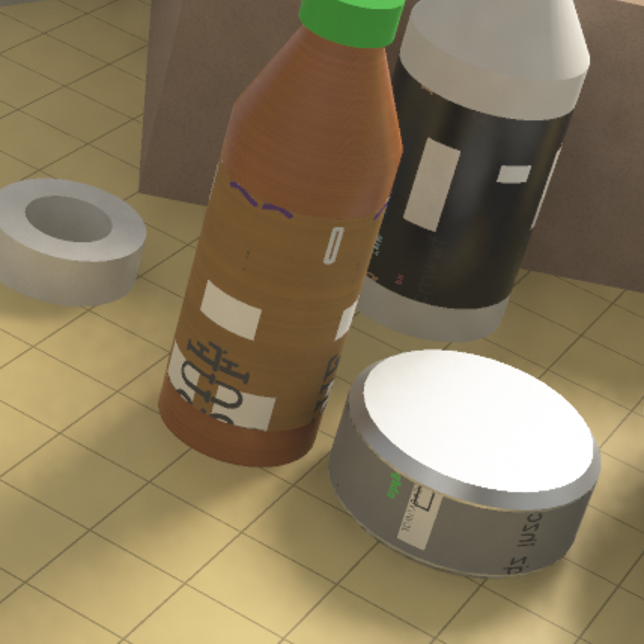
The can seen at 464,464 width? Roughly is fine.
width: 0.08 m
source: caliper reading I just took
0.08 m
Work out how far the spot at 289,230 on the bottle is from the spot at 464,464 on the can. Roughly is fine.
0.09 m
